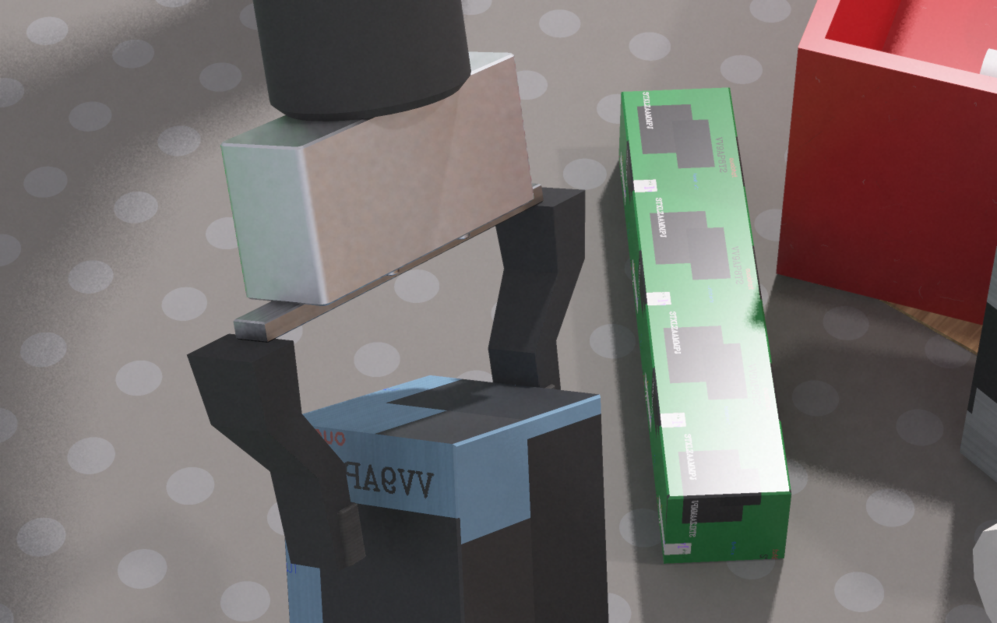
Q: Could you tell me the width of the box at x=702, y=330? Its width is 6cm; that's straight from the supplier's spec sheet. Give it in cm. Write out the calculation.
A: Real span ~ 6.0 cm (as stated)
So the width is 6.0 cm.
